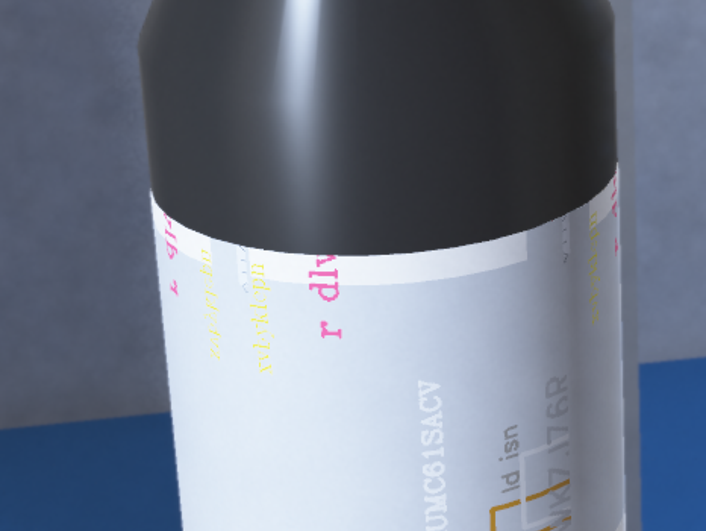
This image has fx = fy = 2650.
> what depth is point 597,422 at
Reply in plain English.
Close to 369 millimetres.
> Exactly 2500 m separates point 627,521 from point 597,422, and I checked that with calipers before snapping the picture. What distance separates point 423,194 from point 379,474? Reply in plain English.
My estimate is 40 millimetres.
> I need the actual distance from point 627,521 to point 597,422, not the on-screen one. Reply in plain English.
That 2500 m doesn't fit this picture. I'd estimate 2495 millimetres.
